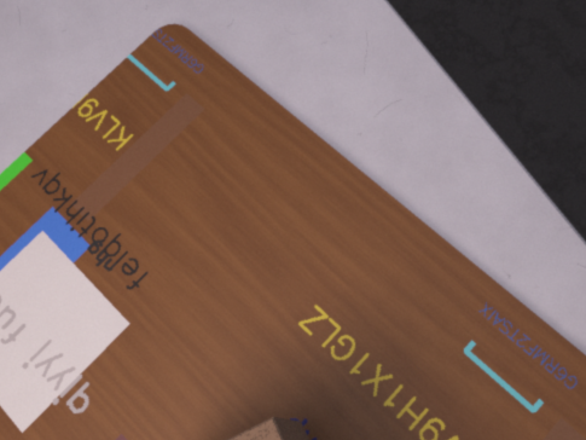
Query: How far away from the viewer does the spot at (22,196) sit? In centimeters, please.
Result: Somewhere near 40.1 centimetres.
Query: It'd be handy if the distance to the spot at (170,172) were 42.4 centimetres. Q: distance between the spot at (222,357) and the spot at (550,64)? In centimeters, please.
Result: That's roughly 92 centimetres.
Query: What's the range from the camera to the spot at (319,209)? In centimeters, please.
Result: The depth is 36.7 centimetres.
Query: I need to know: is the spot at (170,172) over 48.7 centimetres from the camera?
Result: no
